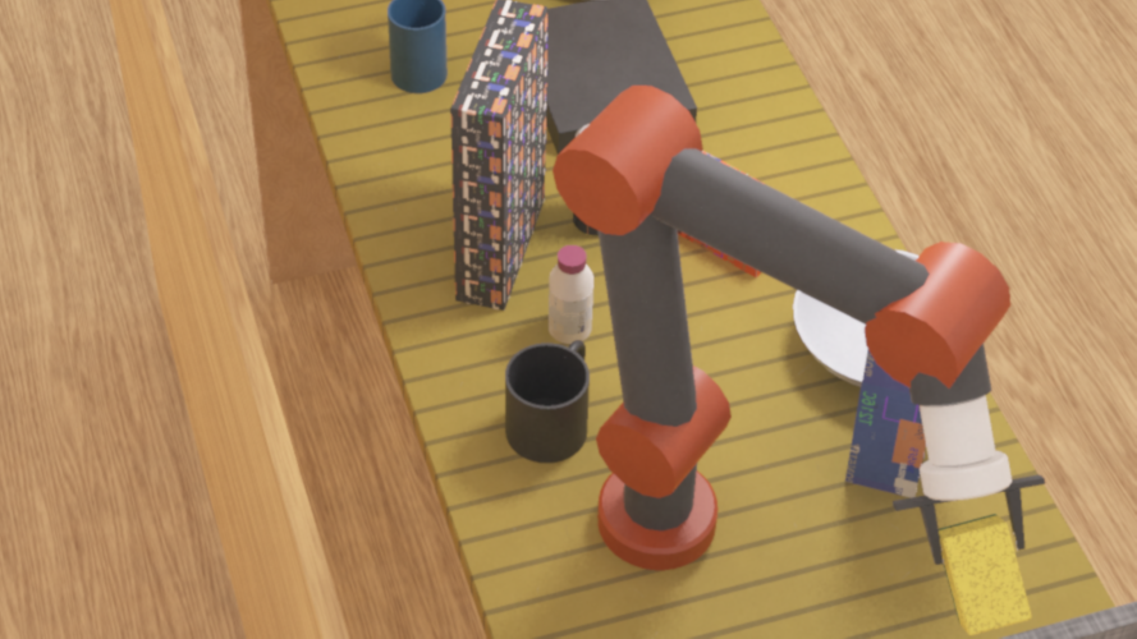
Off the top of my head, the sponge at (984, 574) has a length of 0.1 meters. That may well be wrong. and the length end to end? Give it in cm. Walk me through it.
Depth: about 193.5 cm
Opposite edges: (968, 520), (997, 626)
Size in the image = sqrt((997 - 968)^2 + (626 - 520)^2) = 110 px
Focal length: about 2250 px
Physical size = depth * size in the image / focal length = 193.5 * 110 / 2250 = 9.5 cm
